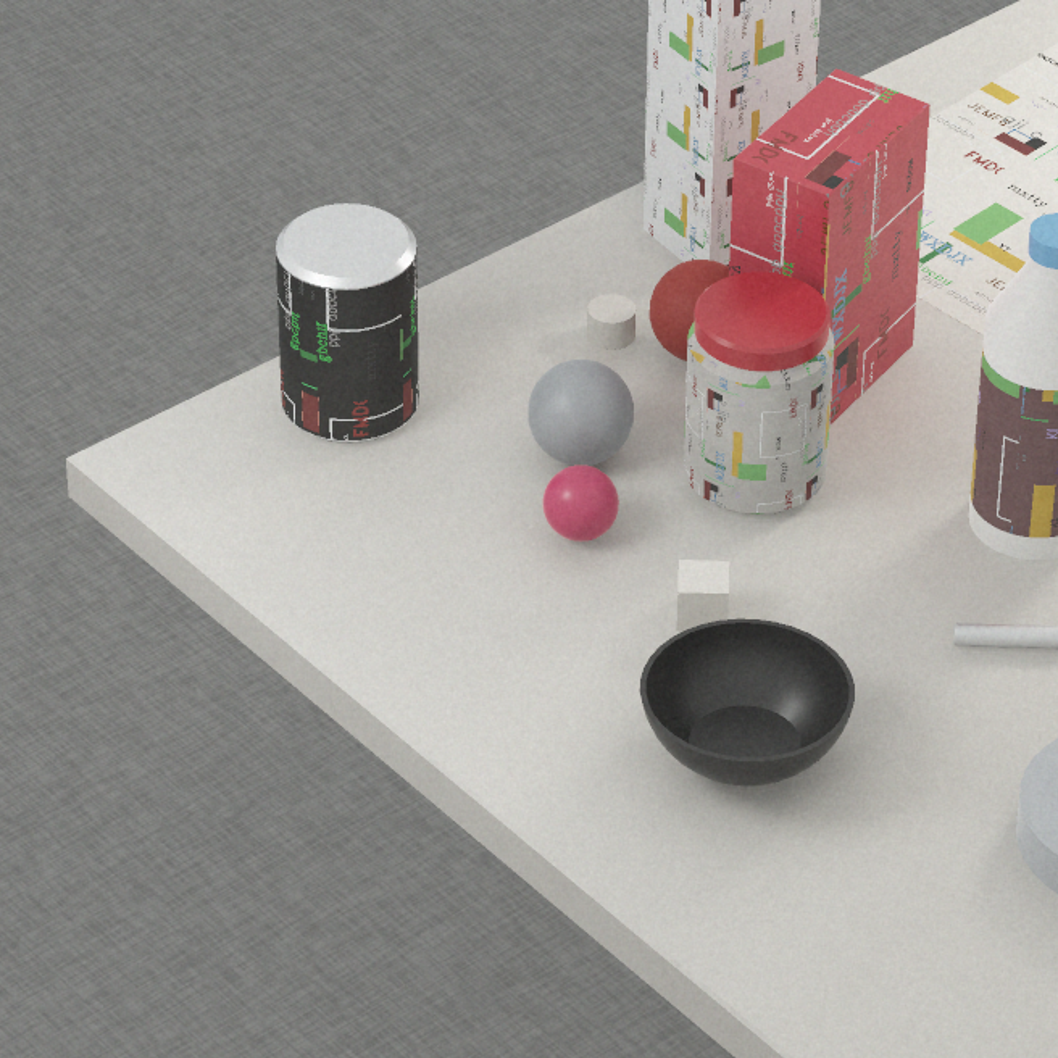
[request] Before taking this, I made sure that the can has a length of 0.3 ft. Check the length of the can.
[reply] 0.3 ft.
